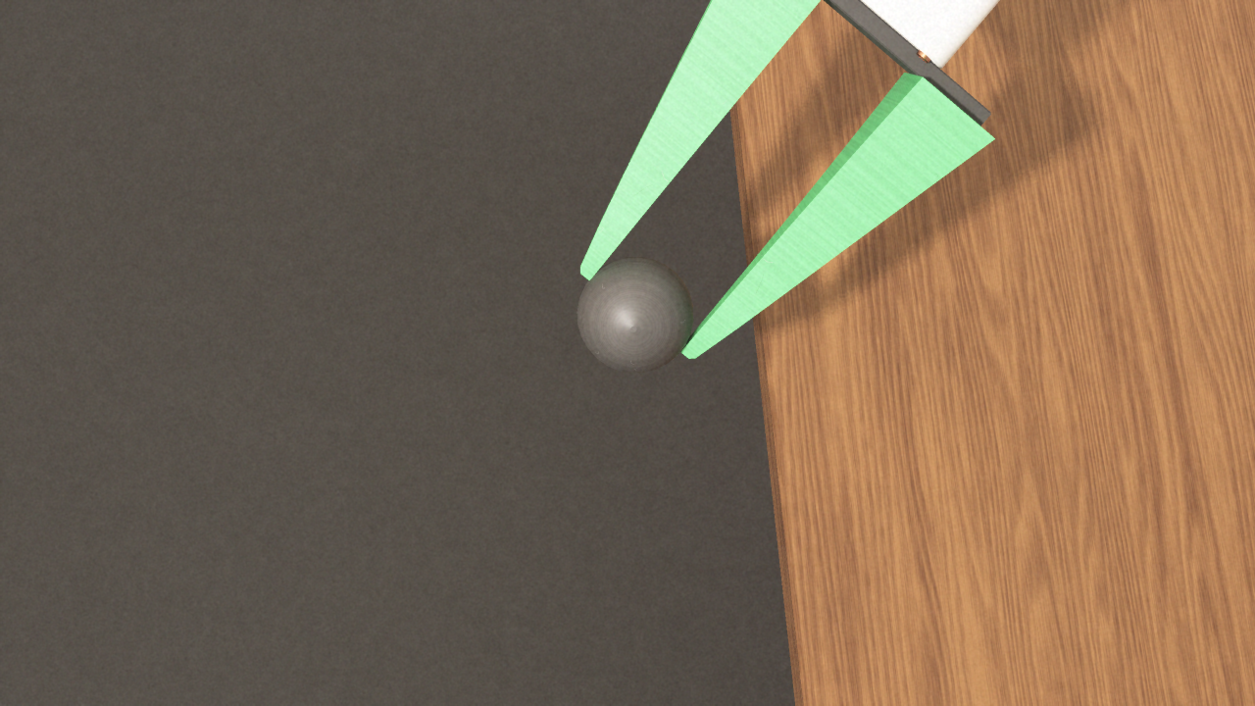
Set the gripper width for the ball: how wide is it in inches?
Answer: 1.5 inches or so.
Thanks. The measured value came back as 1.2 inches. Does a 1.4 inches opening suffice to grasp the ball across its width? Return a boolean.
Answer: true
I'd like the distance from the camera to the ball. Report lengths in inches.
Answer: 12.8 inches from the camera.
